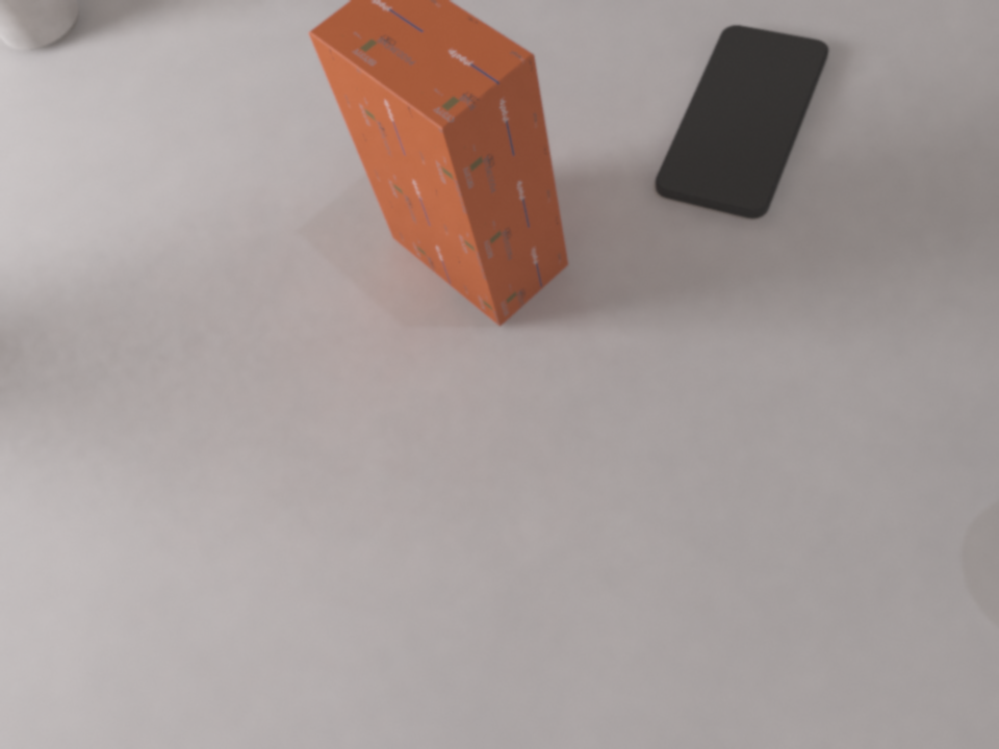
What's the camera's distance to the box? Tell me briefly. Depth: 0.49m.
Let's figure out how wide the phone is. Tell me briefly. Just about 0.077m.
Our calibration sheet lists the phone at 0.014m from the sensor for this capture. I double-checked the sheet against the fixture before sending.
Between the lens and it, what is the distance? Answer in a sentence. I think there's been a mix-up: it looks like 0.676m, not 0.014m.
